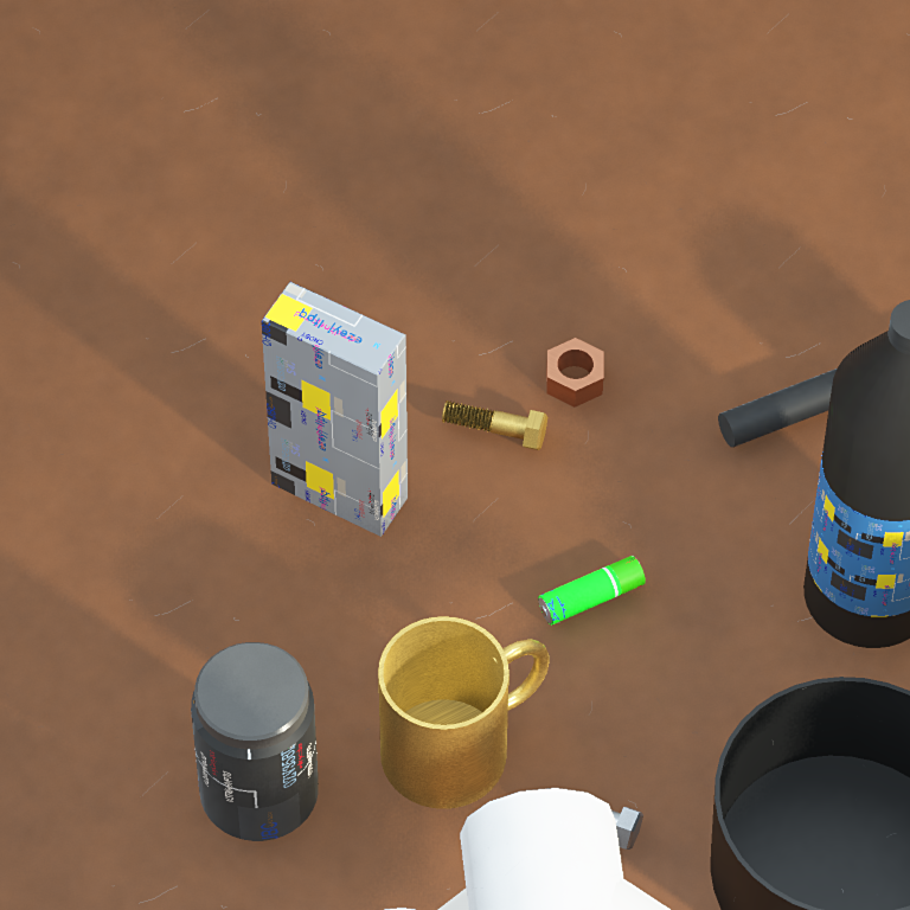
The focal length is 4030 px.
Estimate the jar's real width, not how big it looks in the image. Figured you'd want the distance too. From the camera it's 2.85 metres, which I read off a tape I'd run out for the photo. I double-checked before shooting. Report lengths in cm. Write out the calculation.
Depth = 285.0 cm (from the question)
Edges: (194, 747), (315, 736)
Apparent span = sqrt((315 - 194)**2 + (747 - 736)**2) = 121 px
Actual span = depth * apparent span / focal length = 285.0 * 121 / 4030 = 8.6 cm
